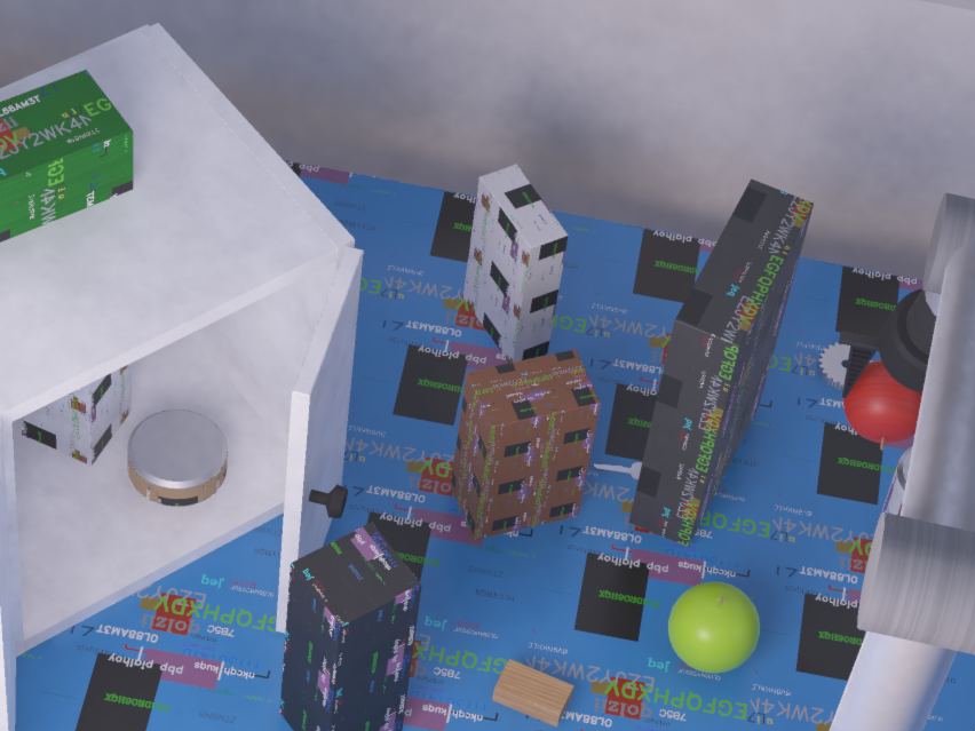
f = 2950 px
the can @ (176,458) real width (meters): 0.08
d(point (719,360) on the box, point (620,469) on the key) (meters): 0.27
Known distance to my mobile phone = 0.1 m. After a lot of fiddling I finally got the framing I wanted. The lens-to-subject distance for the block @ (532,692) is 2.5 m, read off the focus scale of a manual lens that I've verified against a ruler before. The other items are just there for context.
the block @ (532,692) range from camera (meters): 2.5
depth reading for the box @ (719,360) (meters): 2.44
